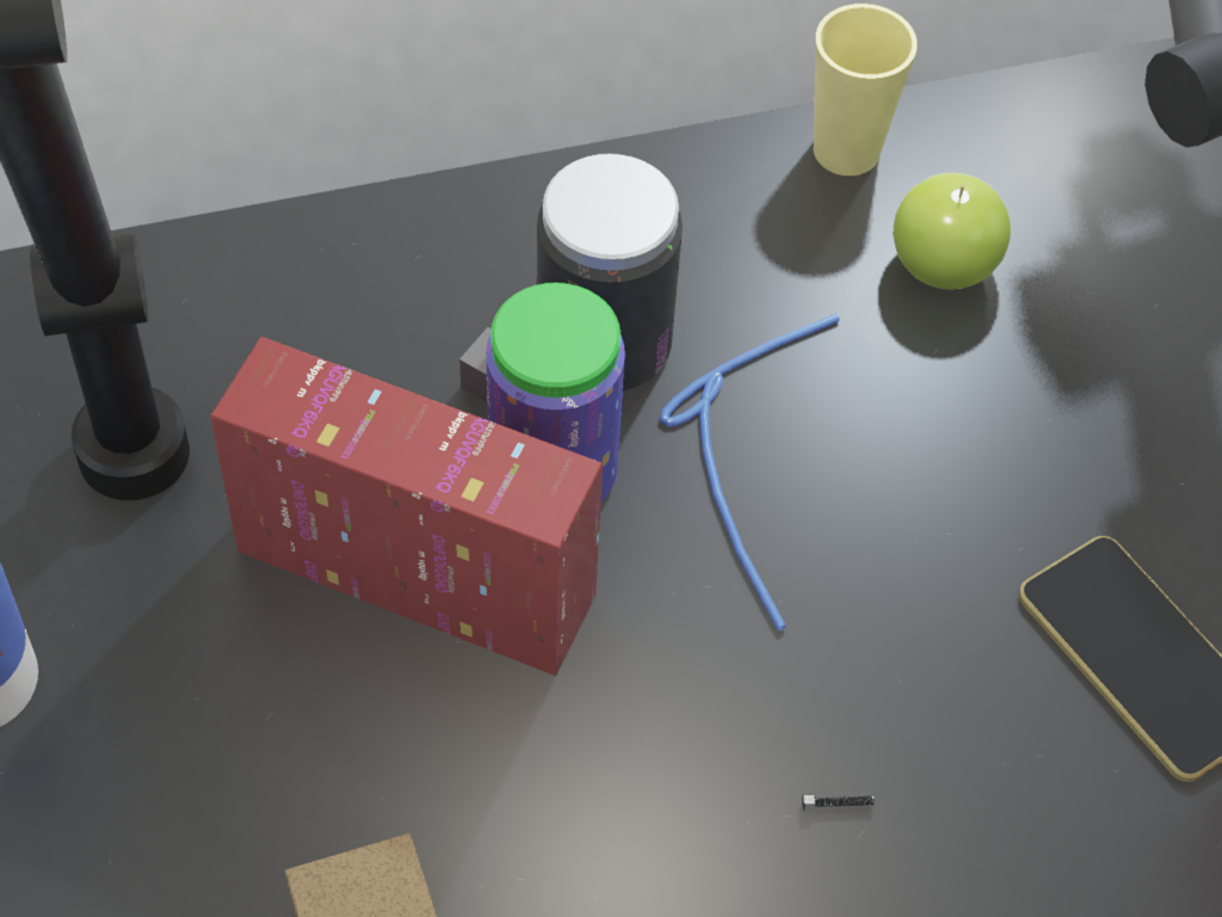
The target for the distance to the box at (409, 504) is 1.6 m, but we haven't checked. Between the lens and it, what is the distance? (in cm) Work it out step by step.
Real size ≈ 24.2 cm
Edges: (213, 426), (596, 576)
Size in the image = √((596 − 213)² + (576 − 426)²) = 411 px
Focal length ≈ 2260 px
Depth = focal length × real size ÷ size in the image = 2260 × 24.2 ÷ 411 = 133.1 cm
